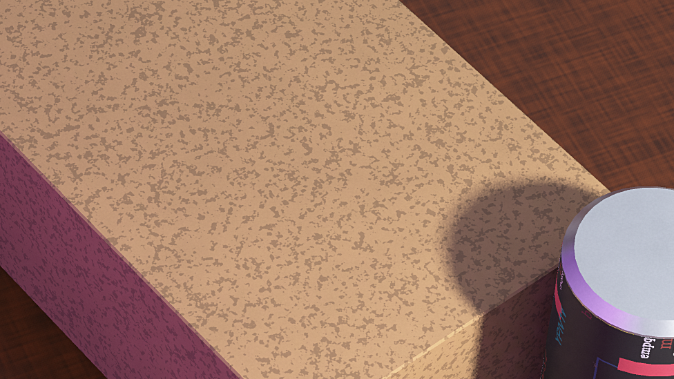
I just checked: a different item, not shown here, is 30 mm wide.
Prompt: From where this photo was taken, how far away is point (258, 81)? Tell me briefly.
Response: 1231 mm or so.

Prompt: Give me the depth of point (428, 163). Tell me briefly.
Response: Depth: 1210 mm.

